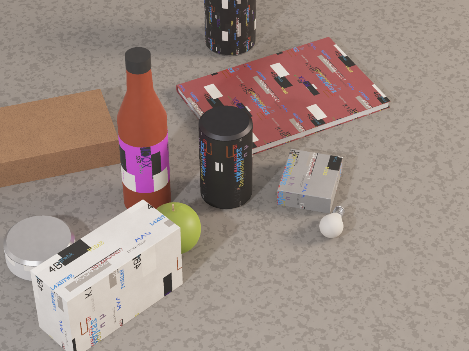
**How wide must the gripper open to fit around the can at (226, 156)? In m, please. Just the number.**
0.06

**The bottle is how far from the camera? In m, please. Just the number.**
1.51

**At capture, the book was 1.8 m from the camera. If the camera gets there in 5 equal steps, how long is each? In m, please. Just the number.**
0.36

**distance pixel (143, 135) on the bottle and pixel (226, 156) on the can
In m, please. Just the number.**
0.11

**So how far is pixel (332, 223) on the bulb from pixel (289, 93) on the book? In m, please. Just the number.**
0.28

